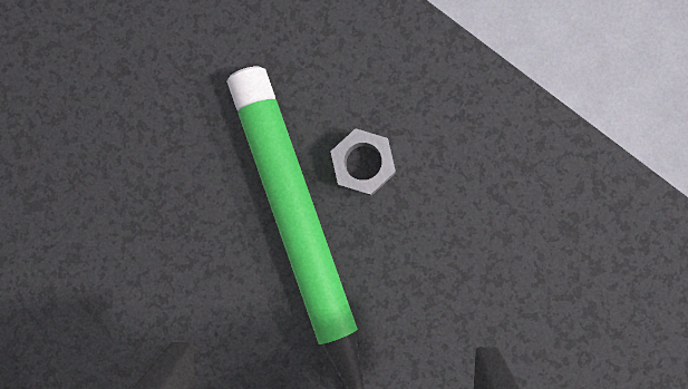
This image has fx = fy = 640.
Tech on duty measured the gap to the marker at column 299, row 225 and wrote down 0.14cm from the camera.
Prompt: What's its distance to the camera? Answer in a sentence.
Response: I think there's been a mix-up: it looks like 20.8cm, not 0.14cm.

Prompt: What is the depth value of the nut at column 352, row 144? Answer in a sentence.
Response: It's roughly 21.1cm from the lens.

